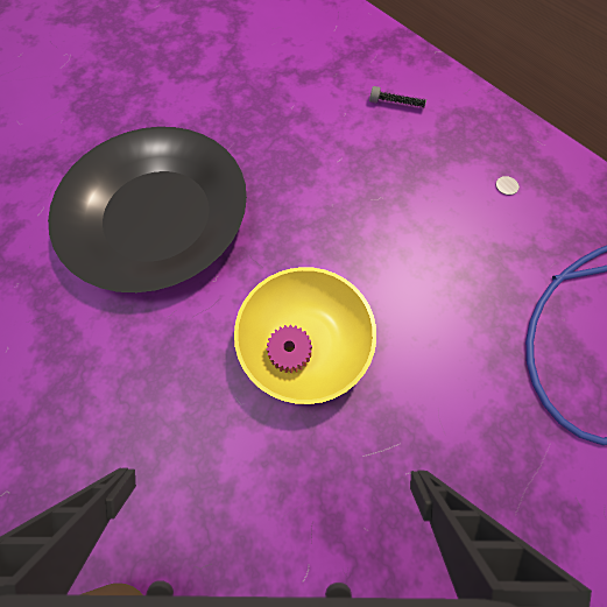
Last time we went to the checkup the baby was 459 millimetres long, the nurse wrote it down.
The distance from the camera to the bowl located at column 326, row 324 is 335 millimetres.
